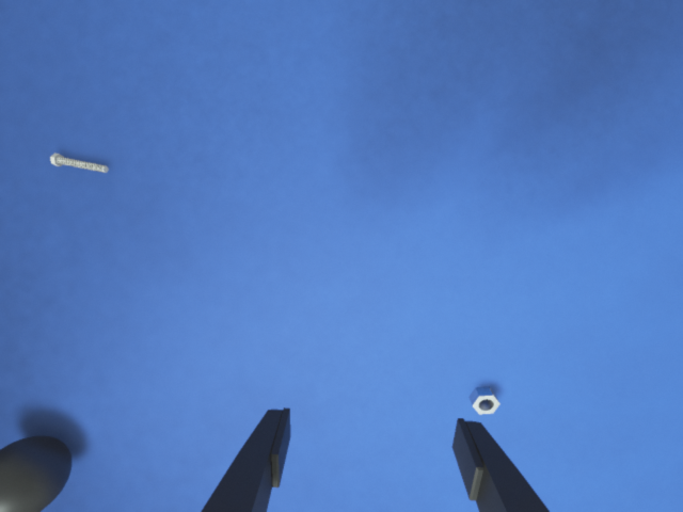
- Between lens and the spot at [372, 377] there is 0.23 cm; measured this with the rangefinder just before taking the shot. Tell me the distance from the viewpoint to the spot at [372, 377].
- That 0.23 cm doesn't fit this picture. I'd estimate 0.23 m.
